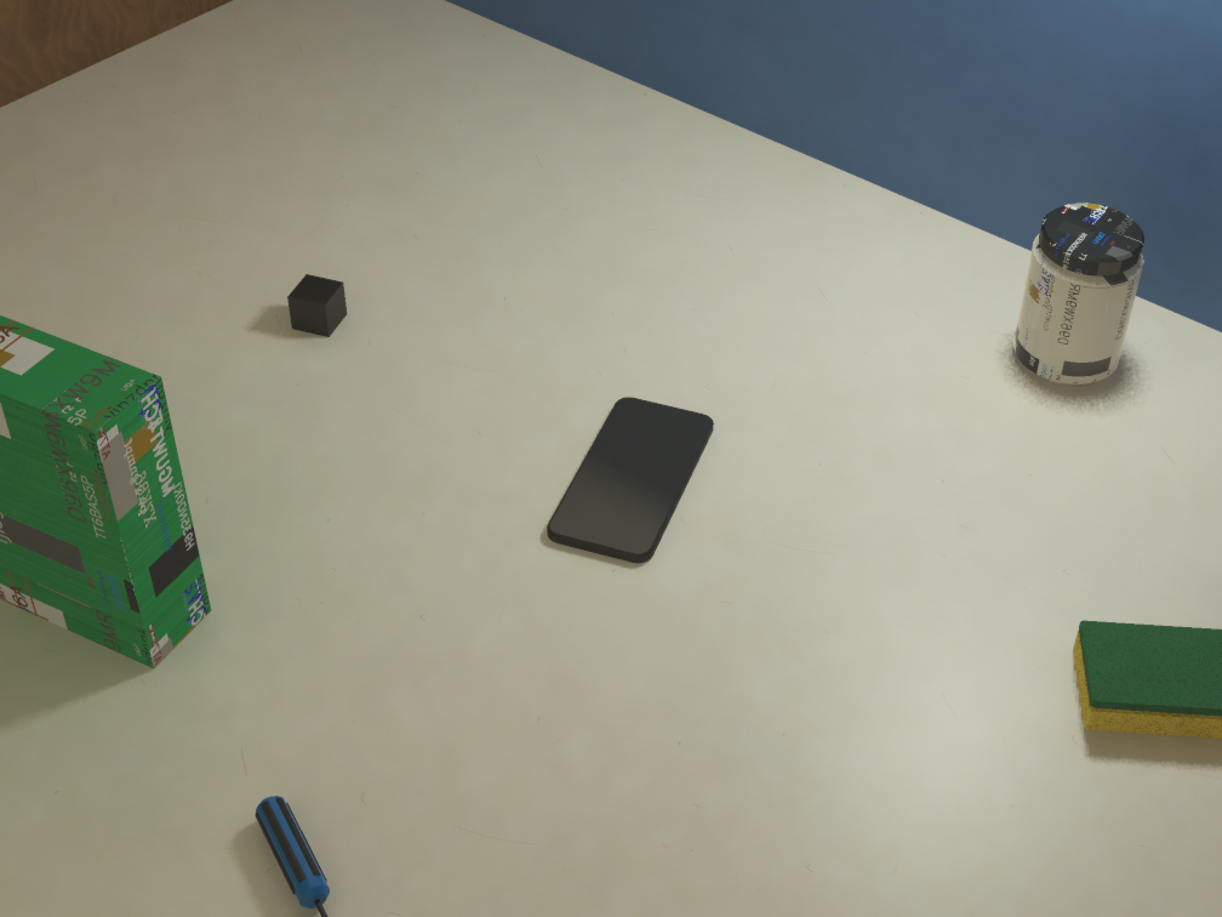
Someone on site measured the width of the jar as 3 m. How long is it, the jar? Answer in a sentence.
It's 5 in long.
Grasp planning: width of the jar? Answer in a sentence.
I think there's been a mix-up: it looks like 3 in, not 3 m.
